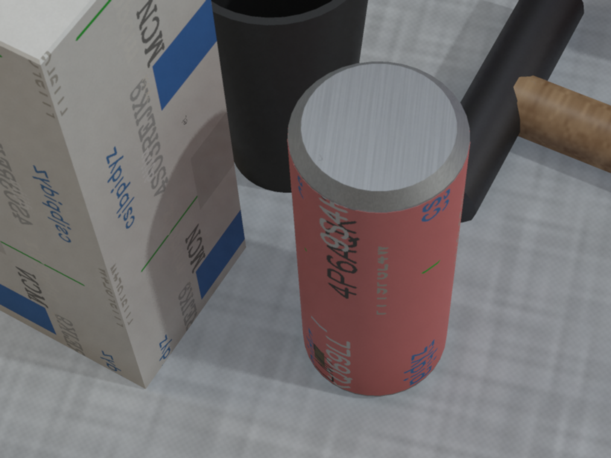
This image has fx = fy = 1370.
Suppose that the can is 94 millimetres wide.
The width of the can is 94 millimetres.
